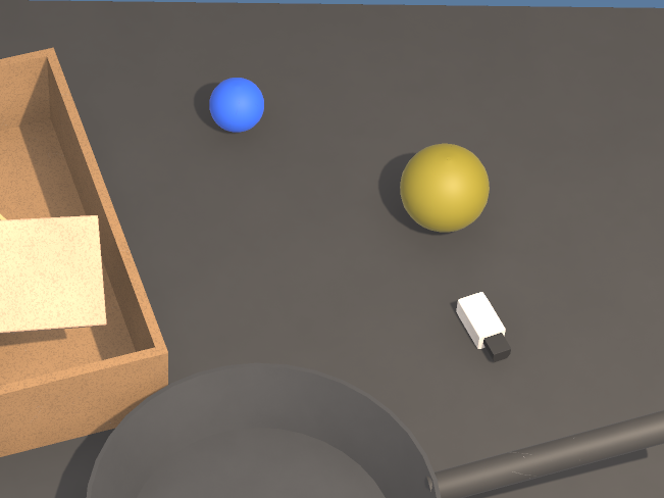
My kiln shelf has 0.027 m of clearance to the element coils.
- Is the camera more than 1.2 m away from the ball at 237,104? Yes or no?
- Yes.
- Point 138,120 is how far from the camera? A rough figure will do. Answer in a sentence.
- Measured from the camera, point 138,120 is 1.8 m away.
